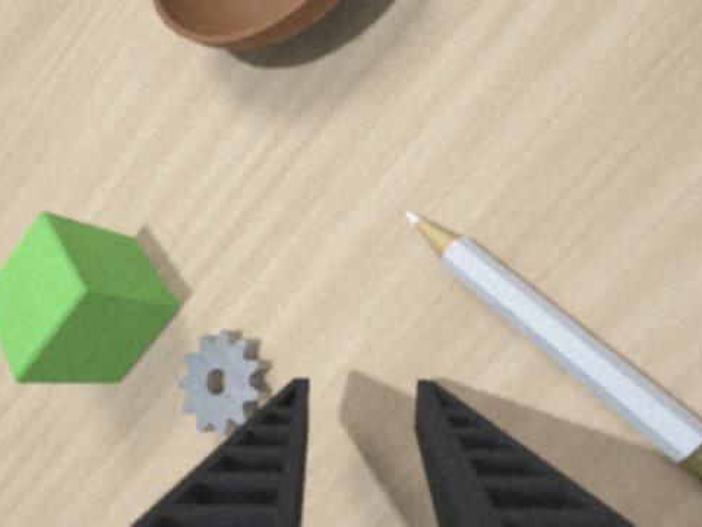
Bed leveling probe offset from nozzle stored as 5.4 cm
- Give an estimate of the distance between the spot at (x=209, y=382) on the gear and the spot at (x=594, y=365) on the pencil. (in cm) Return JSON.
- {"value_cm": 12.8}
